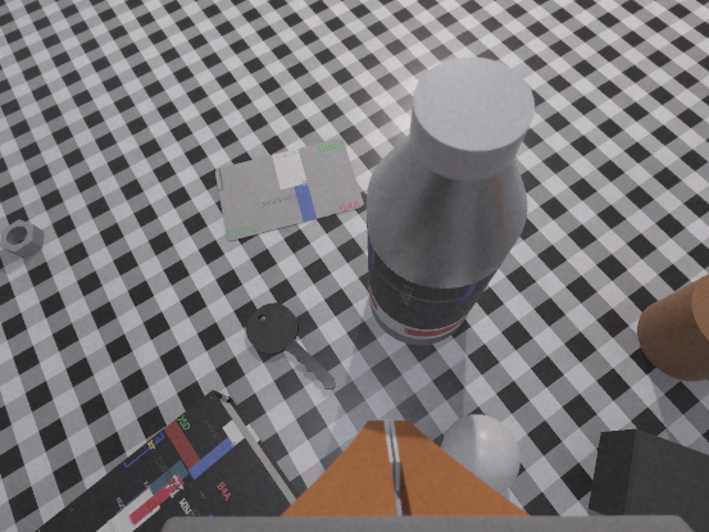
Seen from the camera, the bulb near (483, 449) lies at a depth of 0.197 m.
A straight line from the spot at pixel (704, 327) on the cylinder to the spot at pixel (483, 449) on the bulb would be 0.109 m long.
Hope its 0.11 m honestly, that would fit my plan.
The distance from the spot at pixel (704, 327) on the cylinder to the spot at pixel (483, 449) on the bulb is 0.109 m.
